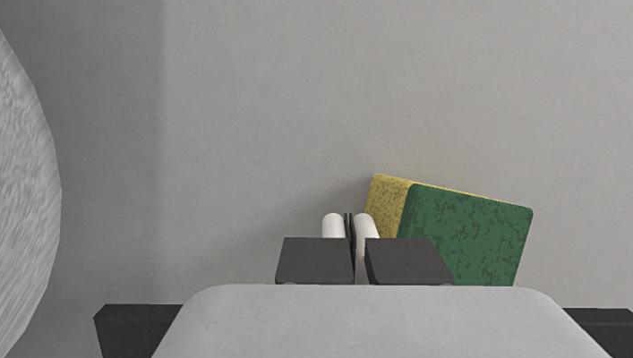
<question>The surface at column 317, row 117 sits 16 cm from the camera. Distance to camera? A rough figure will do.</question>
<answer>16 cm</answer>
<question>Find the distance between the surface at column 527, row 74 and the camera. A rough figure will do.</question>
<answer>around 20 cm</answer>
